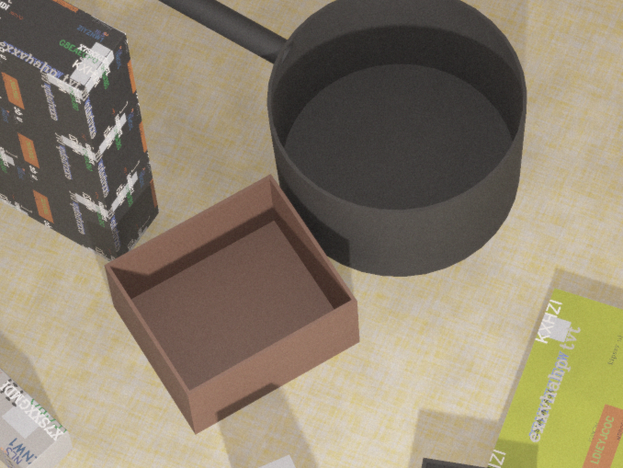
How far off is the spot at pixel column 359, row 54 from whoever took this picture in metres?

2.44 m.

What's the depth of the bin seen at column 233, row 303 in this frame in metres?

2.37 m.

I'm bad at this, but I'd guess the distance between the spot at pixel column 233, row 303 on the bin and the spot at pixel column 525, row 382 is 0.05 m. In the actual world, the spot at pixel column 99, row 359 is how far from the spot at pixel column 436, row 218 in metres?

0.29 m.

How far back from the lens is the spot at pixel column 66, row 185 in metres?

2.31 m.

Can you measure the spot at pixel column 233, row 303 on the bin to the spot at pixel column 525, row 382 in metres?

0.24 m.

